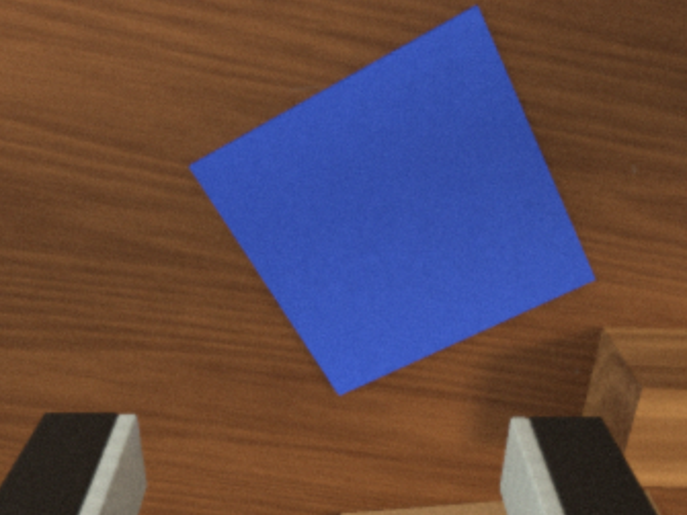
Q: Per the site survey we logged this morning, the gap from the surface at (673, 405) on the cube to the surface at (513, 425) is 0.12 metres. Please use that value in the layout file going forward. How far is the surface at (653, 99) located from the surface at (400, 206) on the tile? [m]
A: 0.068
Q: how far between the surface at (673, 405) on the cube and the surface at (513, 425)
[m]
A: 0.12
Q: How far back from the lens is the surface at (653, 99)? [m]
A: 0.191
